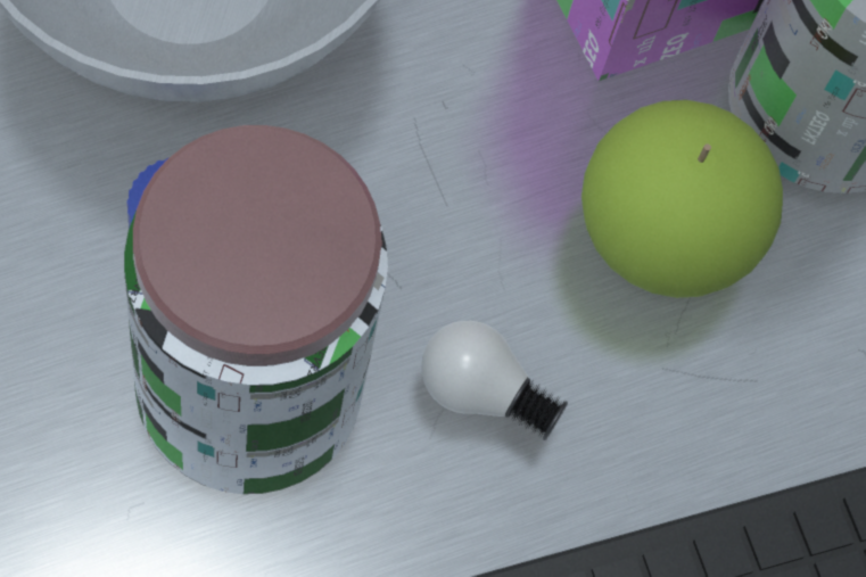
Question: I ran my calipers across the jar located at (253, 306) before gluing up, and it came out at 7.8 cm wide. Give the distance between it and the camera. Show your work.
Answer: Physical size ≈ 7.8 cm (from the question)
Edges: (128, 309), (380, 309)
Size in pixels = 380 − 128 = 252 px
Focal length ≈ 2080 px
Distance from the camera = focal length × physical size ÷ size in pixels = 2080 × 7.8 ÷ 252 = 64.4 cm
